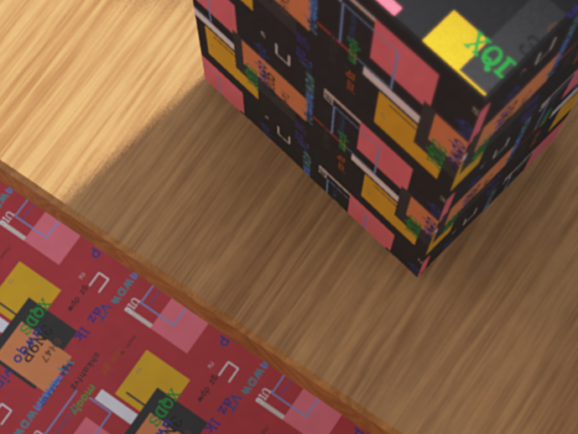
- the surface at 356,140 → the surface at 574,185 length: 101 mm.
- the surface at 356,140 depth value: 368 mm.
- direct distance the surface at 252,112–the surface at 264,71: 46 mm.
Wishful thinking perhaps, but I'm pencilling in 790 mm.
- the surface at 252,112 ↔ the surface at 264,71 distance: 46 mm.
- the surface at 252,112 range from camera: 432 mm.
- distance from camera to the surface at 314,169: 426 mm.
